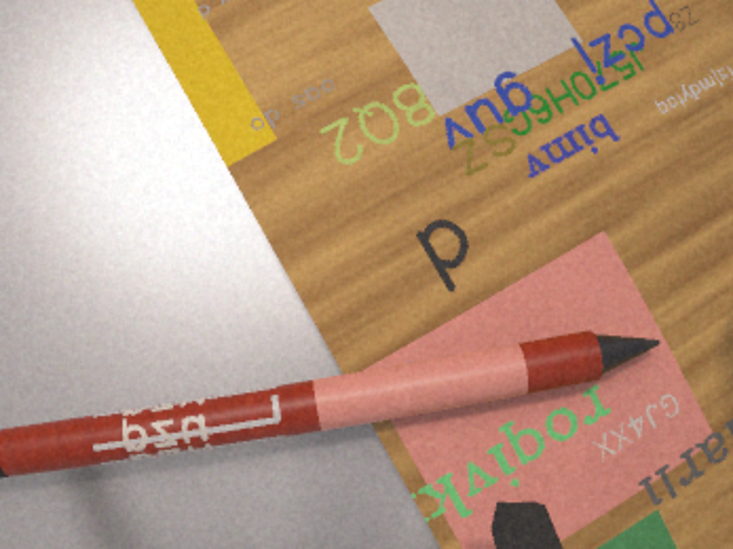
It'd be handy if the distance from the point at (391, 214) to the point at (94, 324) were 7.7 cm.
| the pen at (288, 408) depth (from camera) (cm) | 14.1 |
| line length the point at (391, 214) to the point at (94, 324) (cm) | 6.3 |
